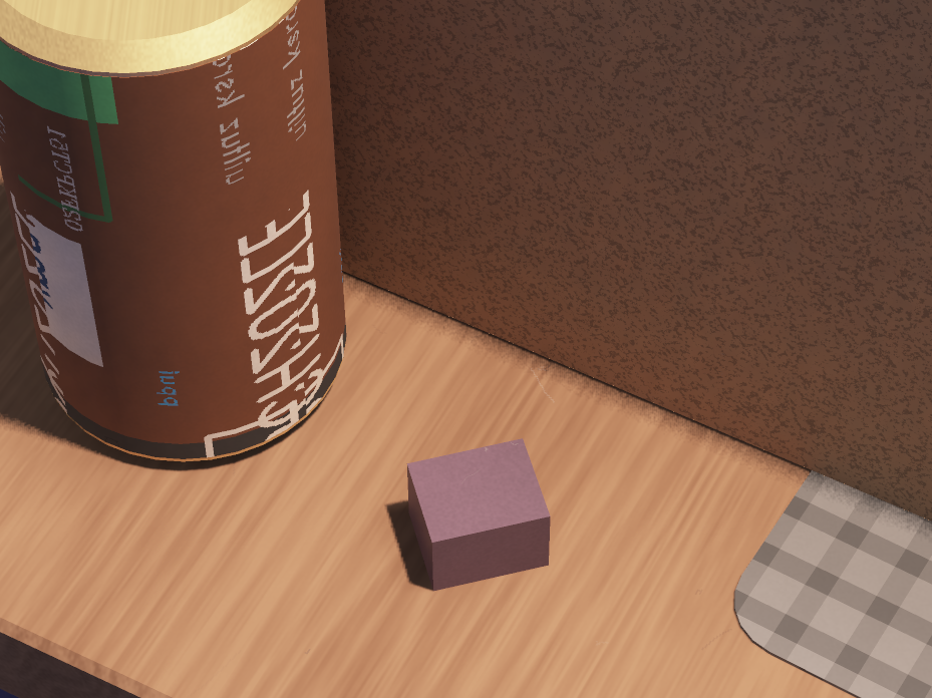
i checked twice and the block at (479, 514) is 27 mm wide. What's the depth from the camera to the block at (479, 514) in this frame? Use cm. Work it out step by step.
Real size = 2.7 cm (as stated)
Edges: (414, 528), (544, 499)
Apparent size = √((544 − 414)² + (528 − 499)²) = 133 px
Focal length ≈ 2610 px
Depth = focal length × real size ÷ apparent size = 2610 × 2.7 ÷ 133 = 53.0 cm
